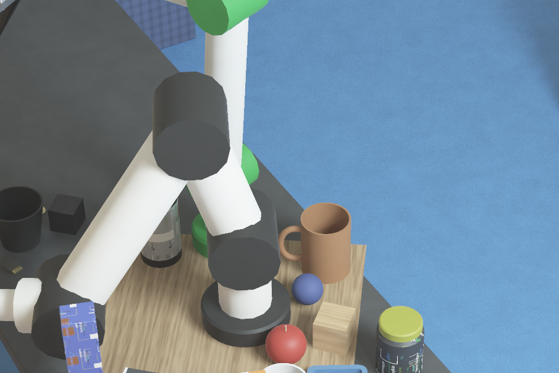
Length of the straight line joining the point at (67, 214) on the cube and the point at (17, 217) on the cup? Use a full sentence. Measured in 3D, the distance from the point at (67, 214) on the cube to the point at (17, 217) on the cup is 0.09 m.
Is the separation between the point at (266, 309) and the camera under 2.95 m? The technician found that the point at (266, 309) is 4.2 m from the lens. no
